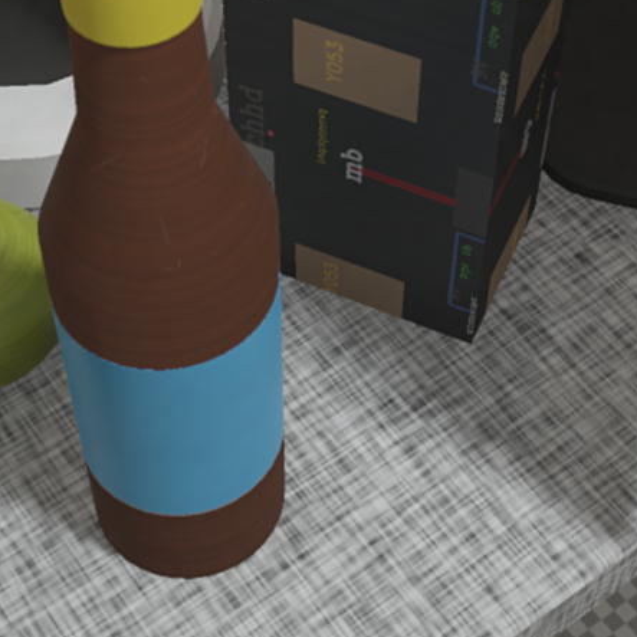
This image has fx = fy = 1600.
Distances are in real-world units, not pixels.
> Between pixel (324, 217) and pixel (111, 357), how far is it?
They're about 14.1cm apart.
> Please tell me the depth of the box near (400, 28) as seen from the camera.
That's 43.9cm.
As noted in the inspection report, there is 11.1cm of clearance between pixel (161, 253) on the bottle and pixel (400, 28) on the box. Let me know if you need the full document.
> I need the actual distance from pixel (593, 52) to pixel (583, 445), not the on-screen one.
16.9cm
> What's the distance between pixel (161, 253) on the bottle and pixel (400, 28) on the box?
I get 11.1cm.
